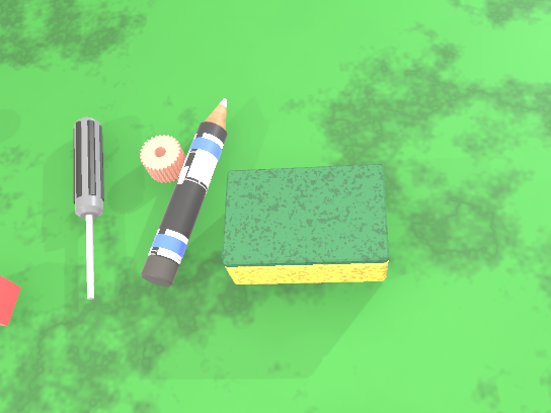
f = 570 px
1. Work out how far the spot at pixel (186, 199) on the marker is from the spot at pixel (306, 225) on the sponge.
Just about 78 millimetres.
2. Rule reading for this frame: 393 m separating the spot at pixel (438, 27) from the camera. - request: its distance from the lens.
I think there's been a mix-up: it looks like 393 millimetres, not 393 m.
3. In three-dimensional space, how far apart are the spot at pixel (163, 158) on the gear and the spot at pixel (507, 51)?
Straight line: 234 millimetres.
